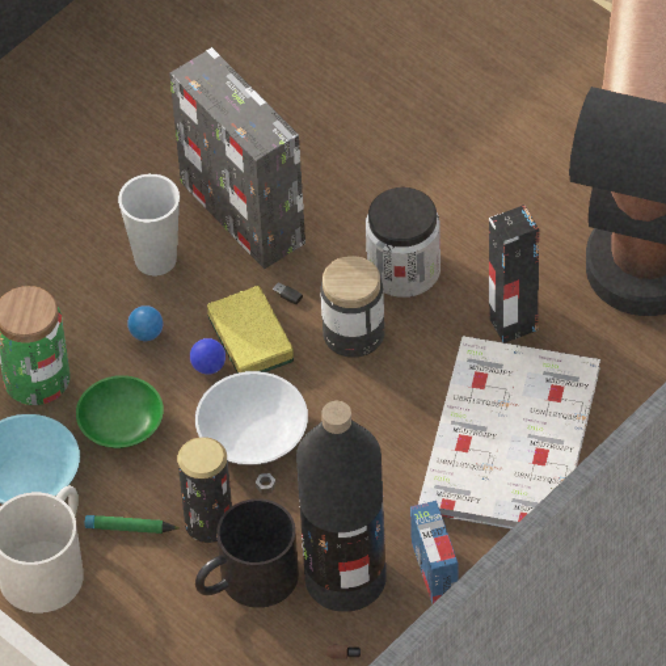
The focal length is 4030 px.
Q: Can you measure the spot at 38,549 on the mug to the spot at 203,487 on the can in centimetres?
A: 22 cm
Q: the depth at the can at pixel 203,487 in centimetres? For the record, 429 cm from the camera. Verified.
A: 429 cm
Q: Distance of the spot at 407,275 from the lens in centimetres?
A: 453 cm
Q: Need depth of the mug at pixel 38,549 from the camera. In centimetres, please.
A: 438 cm
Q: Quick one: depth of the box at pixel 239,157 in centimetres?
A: 447 cm
